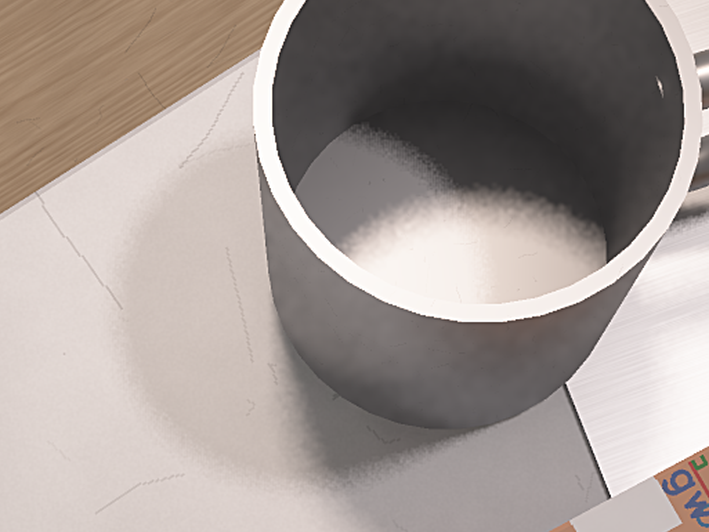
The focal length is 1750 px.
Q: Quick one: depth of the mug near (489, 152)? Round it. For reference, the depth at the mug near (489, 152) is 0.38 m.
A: 0.38 m, going by the figure you gave.
